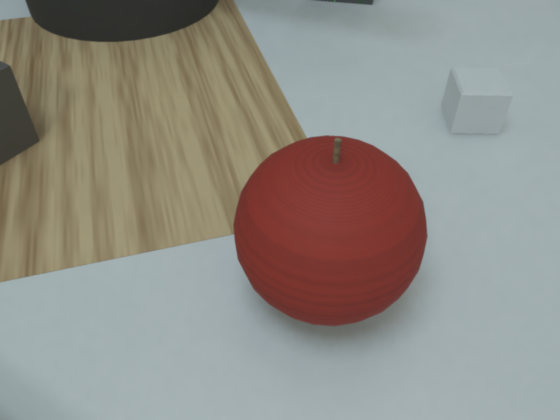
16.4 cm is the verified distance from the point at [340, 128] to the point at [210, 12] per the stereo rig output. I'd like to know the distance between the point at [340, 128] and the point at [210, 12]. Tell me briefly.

Measured in 3D, the distance from the point at [340, 128] to the point at [210, 12] is 16.4 cm.

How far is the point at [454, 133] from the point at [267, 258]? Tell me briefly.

As the crow flies, the point at [454, 133] to the point at [267, 258] is 16.5 cm.

